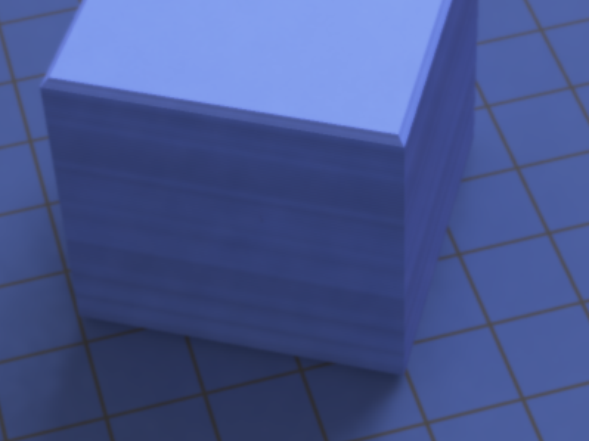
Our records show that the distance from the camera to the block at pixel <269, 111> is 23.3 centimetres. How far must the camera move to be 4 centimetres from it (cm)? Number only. 19.3
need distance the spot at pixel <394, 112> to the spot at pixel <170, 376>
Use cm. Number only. 4.9
